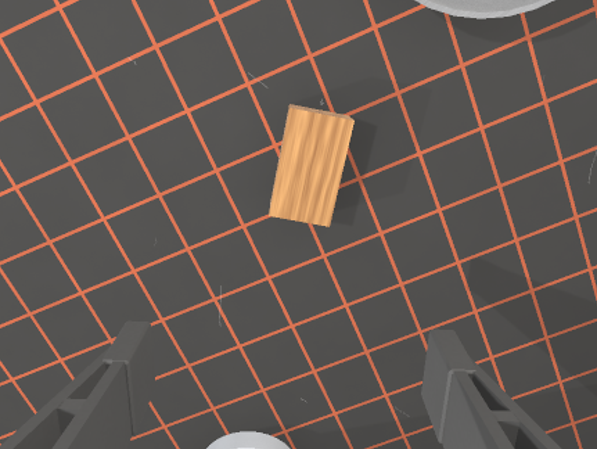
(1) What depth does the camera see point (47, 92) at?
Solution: About 0.292 metres.
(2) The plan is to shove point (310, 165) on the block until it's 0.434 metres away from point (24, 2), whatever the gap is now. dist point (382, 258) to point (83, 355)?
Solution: They're about 0.248 metres apart.
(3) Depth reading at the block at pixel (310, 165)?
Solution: That's 0.285 metres.
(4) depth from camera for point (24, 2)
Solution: 0.272 metres.
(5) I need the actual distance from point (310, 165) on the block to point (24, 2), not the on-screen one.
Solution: Roughly 0.21 metres.
